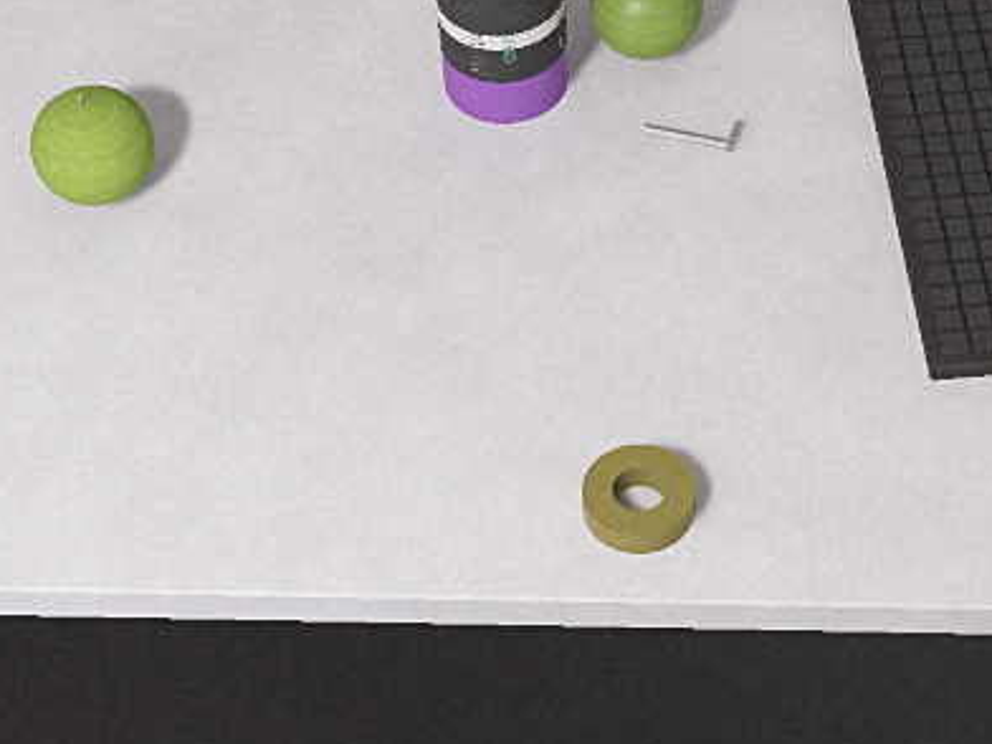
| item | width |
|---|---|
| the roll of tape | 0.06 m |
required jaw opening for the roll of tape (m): 0.06
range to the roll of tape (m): 1.38
